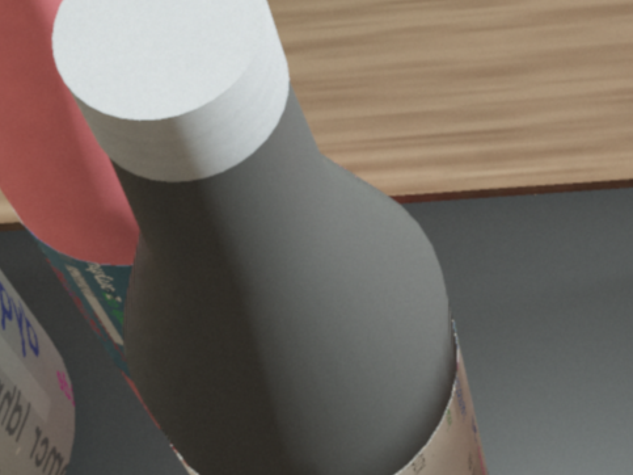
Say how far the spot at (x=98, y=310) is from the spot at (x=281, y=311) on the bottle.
4.4 inches
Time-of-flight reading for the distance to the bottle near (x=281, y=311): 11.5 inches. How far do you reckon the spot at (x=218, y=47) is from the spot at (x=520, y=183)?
9.8 inches
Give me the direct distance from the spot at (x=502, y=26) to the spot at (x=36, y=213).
7.7 inches
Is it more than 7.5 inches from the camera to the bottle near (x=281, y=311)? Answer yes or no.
Yes
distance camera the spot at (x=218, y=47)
9.7 inches
